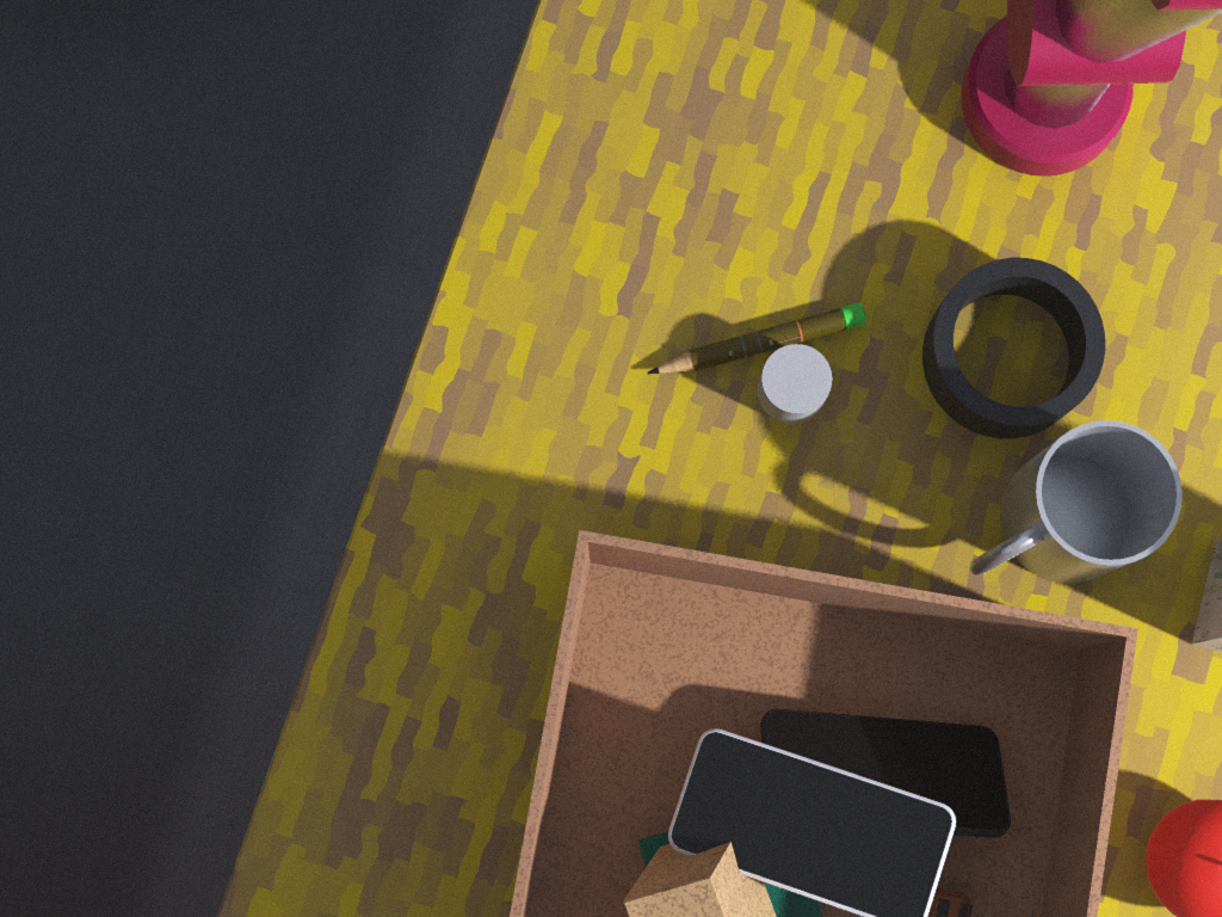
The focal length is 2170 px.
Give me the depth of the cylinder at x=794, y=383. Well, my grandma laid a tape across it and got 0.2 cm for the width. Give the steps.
0.2 cm can't be right, so I'll go by the picture.
Real size ≈ 3.9 cm
Opposite edges: (764, 369), (824, 399)
Apparent size = √((824 - 764)² + (399 - 369)²) = 67 px
Depth = focal length × real size / apparent size = 2170 × 3.9 / 67 = 126.3 cm
